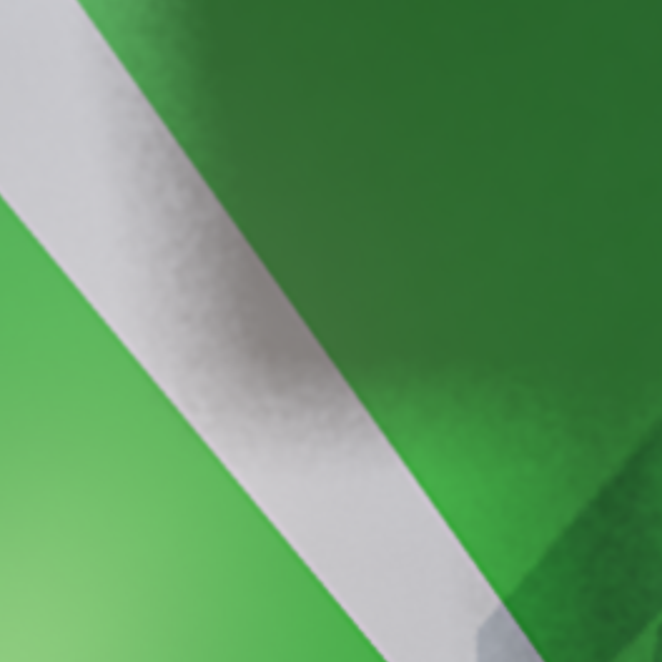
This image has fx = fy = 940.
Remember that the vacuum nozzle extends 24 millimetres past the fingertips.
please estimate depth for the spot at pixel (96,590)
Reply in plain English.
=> About 100 millimetres from the camera.
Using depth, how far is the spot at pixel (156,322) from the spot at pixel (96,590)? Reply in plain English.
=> Looks like 33 millimetres.
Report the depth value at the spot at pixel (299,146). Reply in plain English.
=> Approximately 80 millimetres.
